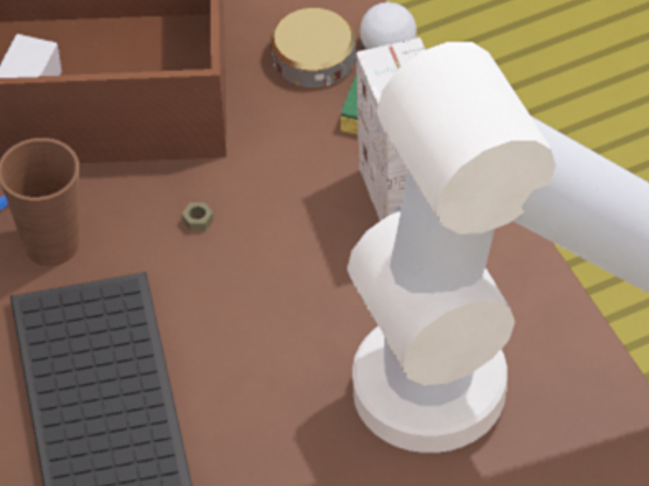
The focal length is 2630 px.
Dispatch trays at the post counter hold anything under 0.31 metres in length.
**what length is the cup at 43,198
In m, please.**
Approximately 0.12 metres.

